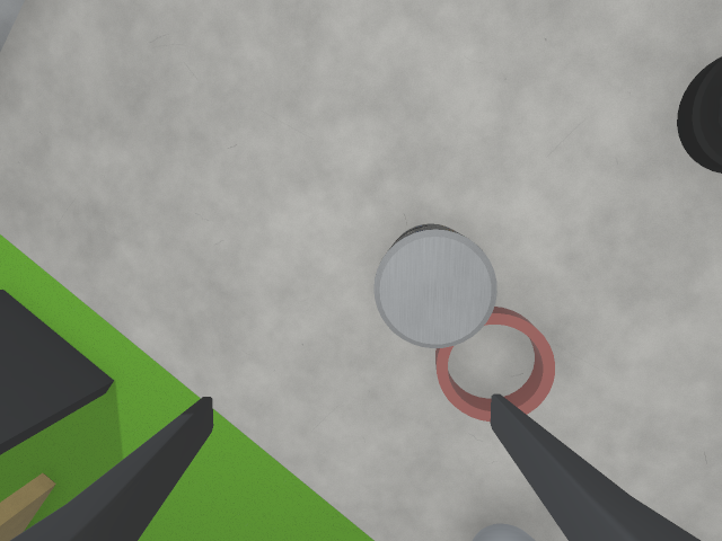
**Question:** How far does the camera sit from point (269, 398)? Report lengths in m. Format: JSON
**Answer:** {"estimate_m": 0.384}

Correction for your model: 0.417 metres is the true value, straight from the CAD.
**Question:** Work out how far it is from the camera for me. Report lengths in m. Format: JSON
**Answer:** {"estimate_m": 0.417}

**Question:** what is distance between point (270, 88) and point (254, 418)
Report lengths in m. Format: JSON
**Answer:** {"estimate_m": 0.338}

